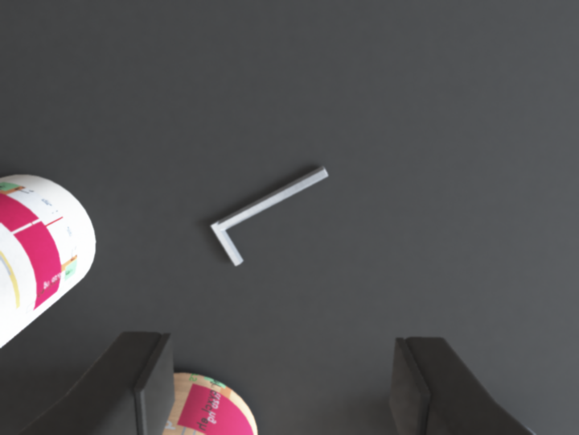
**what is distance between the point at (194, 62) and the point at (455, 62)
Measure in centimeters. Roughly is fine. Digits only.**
10

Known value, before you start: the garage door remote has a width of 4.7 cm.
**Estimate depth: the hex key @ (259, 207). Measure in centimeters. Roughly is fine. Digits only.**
17

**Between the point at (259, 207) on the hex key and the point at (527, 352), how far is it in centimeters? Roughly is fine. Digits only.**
13

